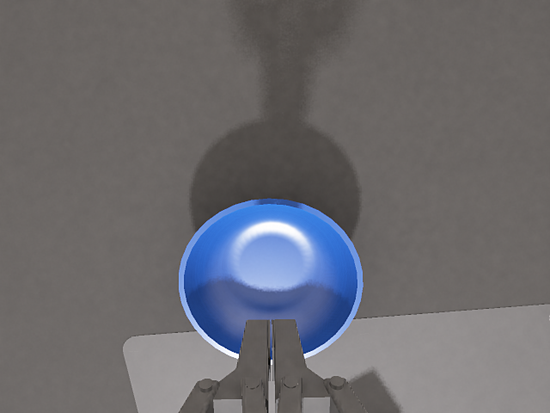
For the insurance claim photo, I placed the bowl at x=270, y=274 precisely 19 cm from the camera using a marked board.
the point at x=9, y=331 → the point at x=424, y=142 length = 25.2 cm
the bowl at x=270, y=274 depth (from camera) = 19 cm
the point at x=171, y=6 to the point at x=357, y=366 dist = 21.5 cm
